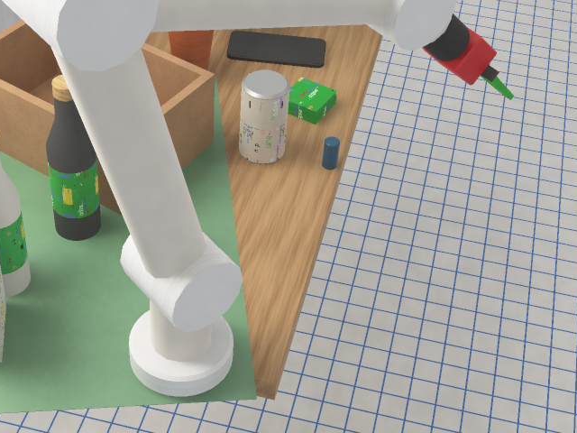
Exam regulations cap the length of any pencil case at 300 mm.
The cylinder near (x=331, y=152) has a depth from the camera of 1485 mm.
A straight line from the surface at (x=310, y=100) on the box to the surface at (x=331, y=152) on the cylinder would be 133 mm long.
